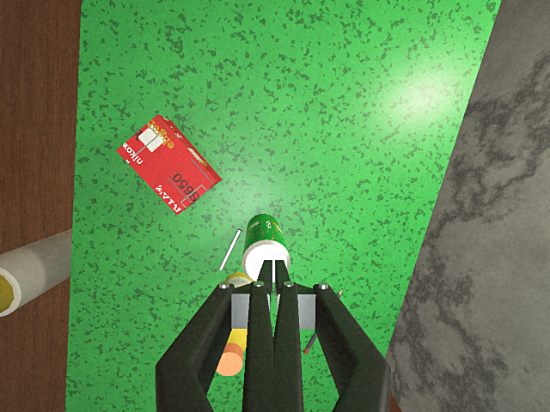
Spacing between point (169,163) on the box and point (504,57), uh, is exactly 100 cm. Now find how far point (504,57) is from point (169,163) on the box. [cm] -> 100 centimeters
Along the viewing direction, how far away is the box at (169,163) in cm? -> 38.8 centimeters
